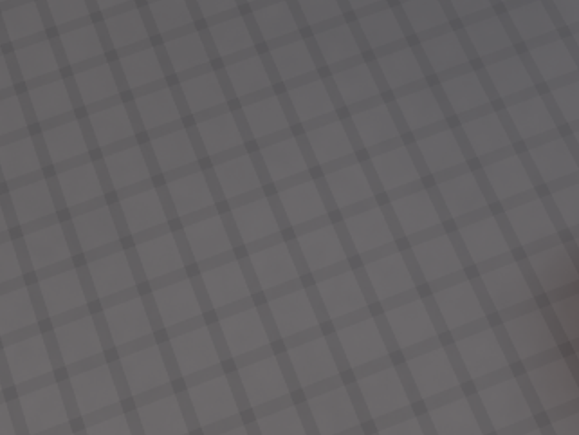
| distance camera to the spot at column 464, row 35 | 210 millimeters |
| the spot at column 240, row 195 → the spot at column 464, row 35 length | 72 millimeters |
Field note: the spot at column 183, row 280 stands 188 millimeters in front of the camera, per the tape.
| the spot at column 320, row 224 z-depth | 193 millimeters |
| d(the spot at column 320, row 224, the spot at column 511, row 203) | 46 millimeters |
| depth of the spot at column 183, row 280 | 188 millimeters |
